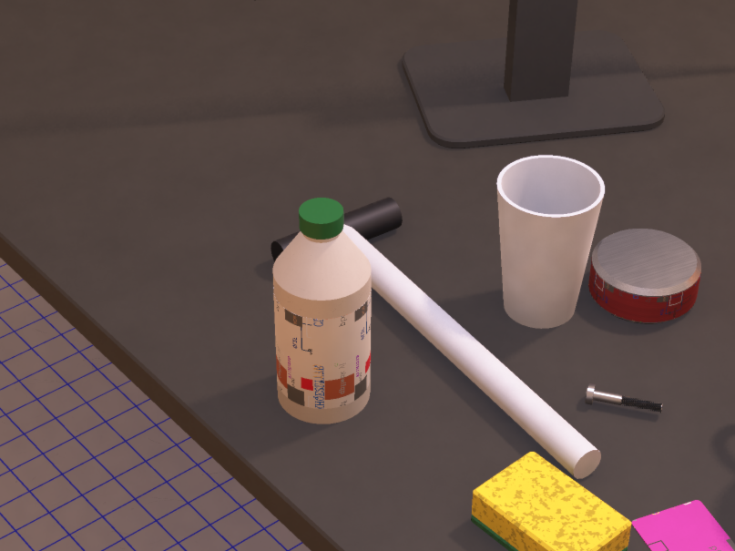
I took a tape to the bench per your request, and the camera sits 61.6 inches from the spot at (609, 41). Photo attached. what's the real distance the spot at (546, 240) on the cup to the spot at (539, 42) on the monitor I get 12.8 inches.
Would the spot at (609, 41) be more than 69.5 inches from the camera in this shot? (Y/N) N
